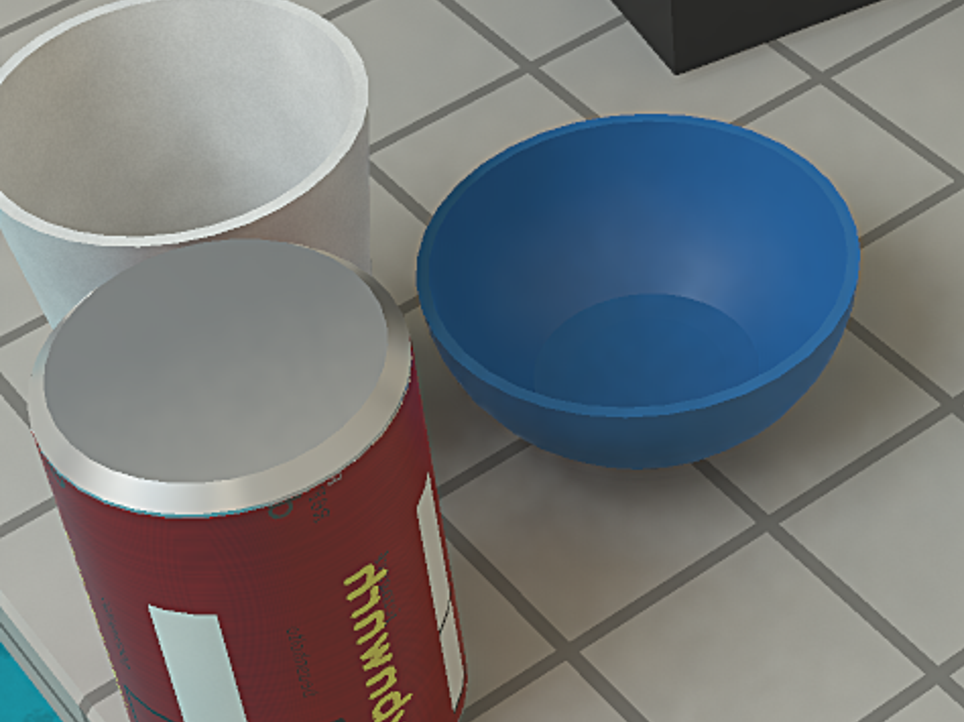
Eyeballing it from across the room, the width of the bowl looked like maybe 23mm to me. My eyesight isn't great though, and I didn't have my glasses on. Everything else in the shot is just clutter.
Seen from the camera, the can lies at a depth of 458mm.
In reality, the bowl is 102mm wide.
